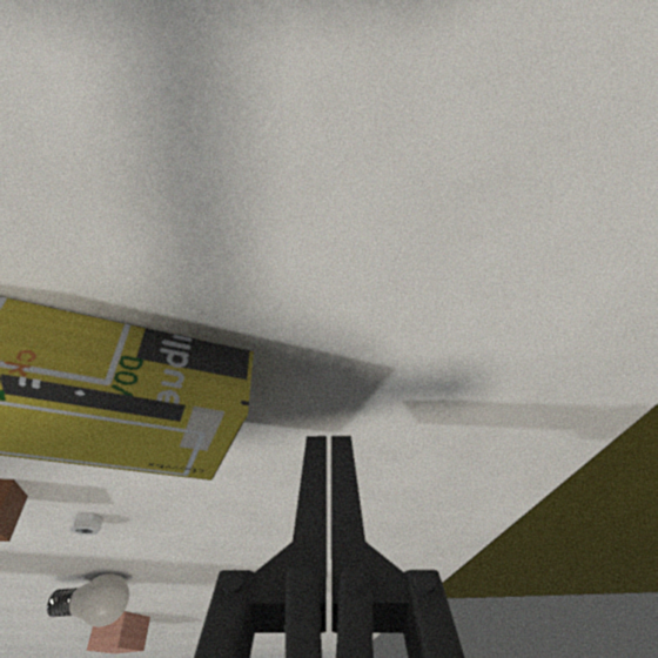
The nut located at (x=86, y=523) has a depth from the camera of 217 millimeters.
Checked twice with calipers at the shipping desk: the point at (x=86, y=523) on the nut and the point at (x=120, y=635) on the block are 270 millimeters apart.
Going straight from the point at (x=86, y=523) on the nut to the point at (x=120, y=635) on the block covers 270 millimeters.
